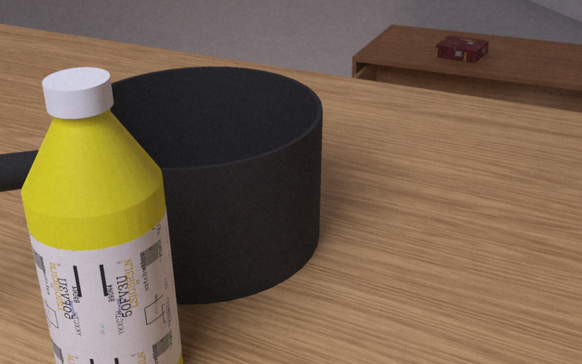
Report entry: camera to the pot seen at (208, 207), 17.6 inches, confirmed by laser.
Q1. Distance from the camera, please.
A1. 17.6 inches.

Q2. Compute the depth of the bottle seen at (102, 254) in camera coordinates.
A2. Around 13.7 inches.

